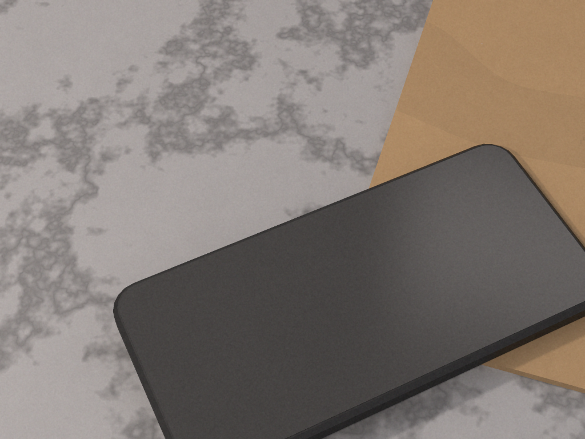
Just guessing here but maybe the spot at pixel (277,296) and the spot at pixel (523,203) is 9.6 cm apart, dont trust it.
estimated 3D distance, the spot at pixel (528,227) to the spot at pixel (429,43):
9.1 cm
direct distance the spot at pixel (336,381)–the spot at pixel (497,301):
5.5 cm
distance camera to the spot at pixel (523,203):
31.8 cm
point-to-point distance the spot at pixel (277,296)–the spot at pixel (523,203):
8.5 cm
